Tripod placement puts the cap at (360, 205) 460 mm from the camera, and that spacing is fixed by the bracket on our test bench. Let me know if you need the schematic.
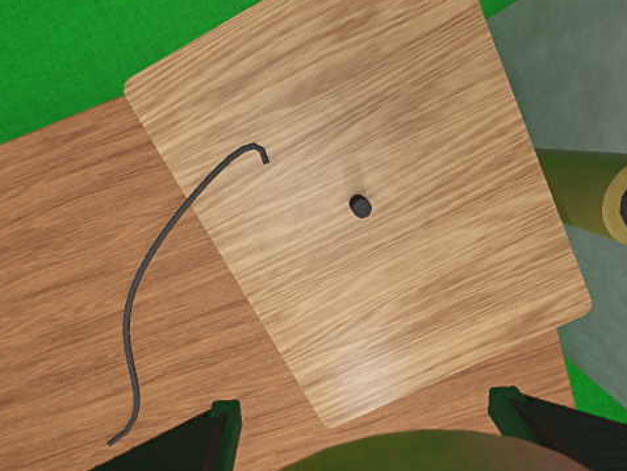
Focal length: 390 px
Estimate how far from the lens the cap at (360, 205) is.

460 mm

